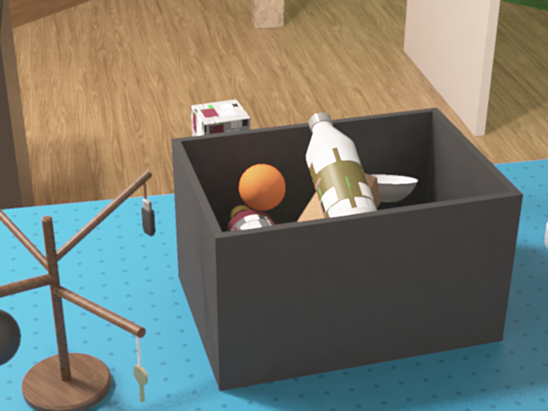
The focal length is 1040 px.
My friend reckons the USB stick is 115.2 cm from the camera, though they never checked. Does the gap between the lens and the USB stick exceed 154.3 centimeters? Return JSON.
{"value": false}
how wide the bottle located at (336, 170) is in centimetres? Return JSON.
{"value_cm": 6.2}
